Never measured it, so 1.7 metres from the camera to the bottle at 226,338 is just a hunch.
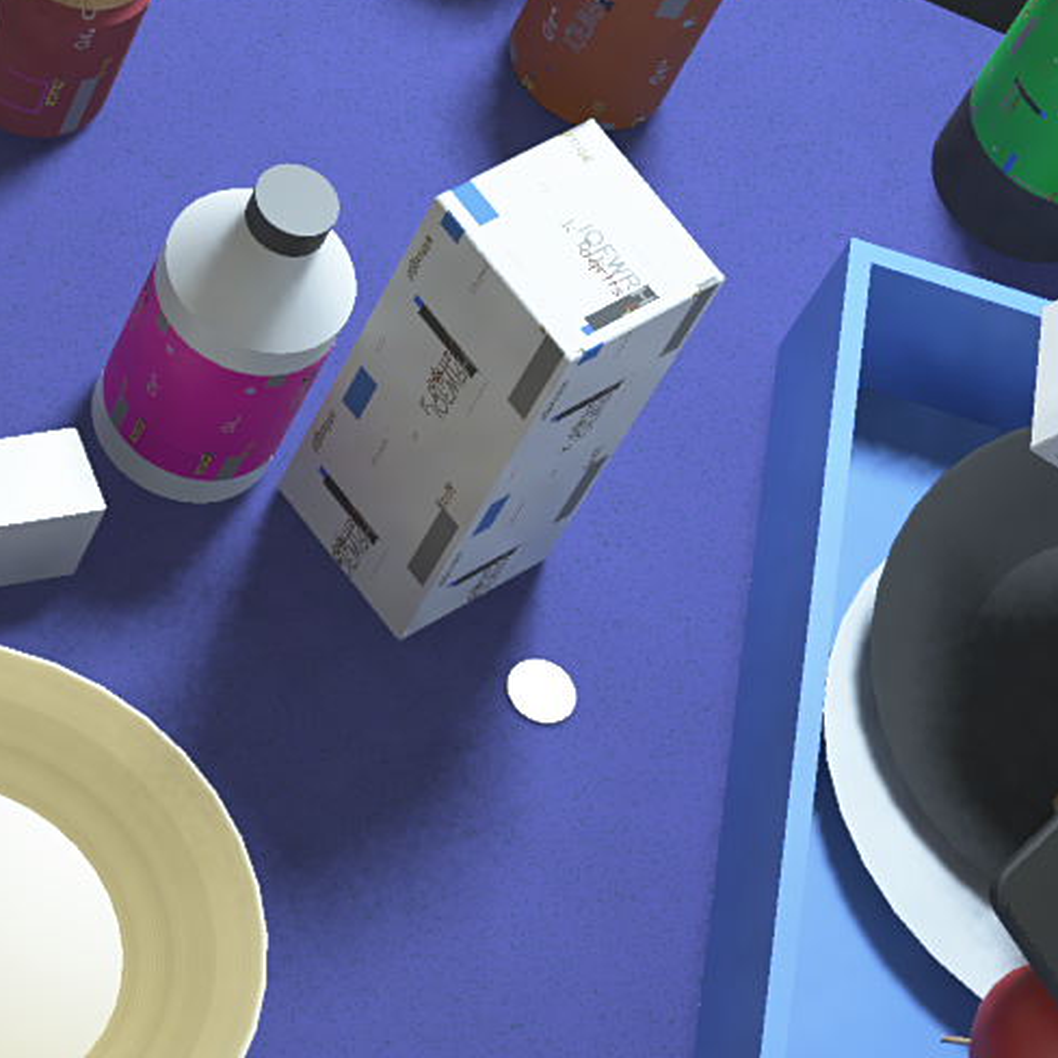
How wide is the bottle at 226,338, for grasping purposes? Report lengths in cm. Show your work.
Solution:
Depth ≈ 176.6 cm
Edge pixels: (143, 286), (317, 373)
Apparent size = √((317 - 143)² + (373 - 286)²) = 195 px
Focal length ≈ 5050 px
Real size = depth × apparent size / focal length = 176.6 × 195 / 5050 = 6.8 cm
